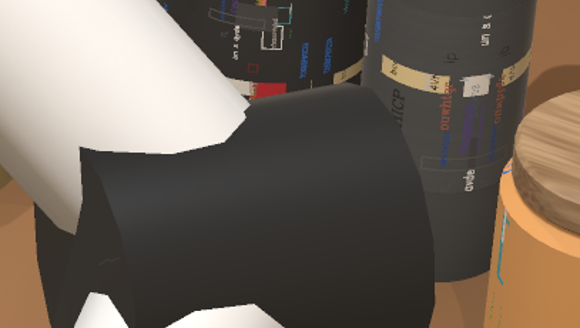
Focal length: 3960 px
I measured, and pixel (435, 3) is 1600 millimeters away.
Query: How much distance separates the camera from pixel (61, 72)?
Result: 959 millimeters.
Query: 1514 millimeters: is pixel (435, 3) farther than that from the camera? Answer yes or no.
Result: Yes.
